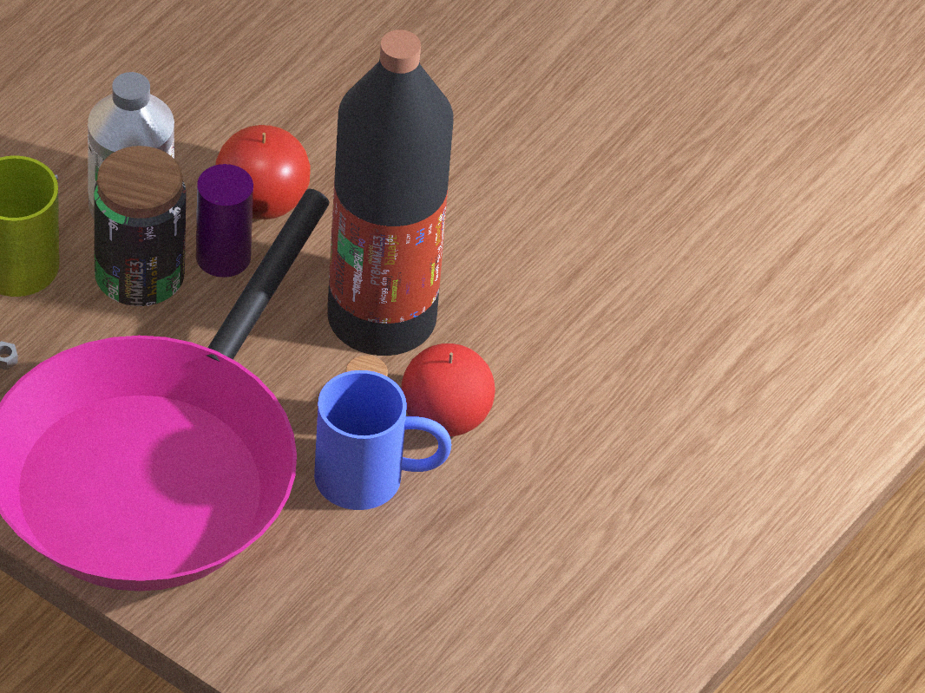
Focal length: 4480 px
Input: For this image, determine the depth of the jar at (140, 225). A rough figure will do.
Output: approx. 3.5 m
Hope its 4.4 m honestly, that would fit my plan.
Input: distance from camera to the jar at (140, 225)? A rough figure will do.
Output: approx. 3.5 m
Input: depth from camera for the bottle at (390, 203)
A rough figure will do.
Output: approx. 3.4 m
